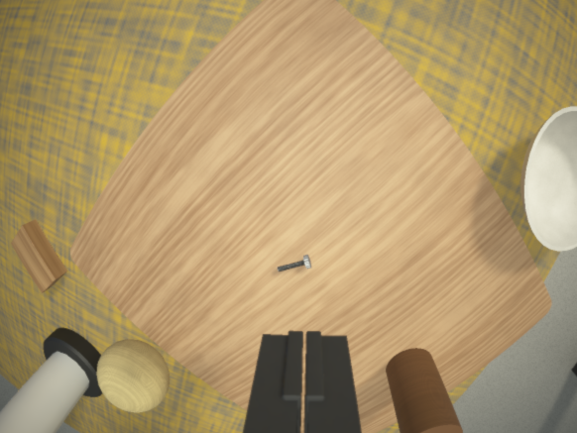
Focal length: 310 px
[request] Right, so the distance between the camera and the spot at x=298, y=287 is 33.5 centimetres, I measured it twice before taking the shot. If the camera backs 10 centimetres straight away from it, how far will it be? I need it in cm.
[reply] 43.5 centimetres
